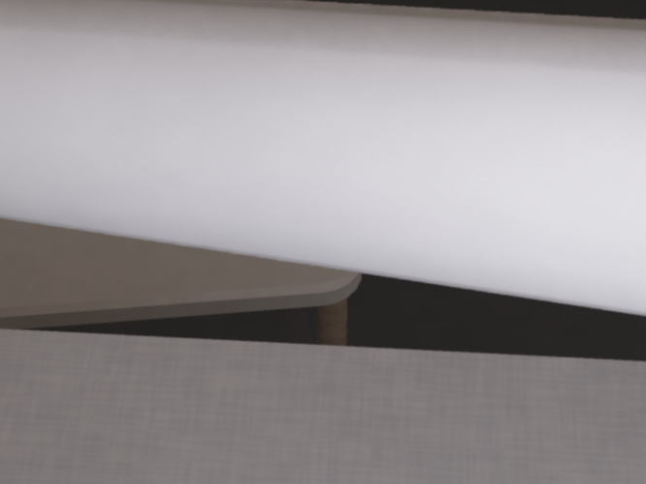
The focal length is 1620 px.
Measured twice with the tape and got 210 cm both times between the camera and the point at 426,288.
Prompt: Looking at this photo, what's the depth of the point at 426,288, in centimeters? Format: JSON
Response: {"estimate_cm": 210}

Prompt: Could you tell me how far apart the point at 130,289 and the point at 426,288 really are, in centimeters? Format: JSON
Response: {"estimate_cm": 69.6}

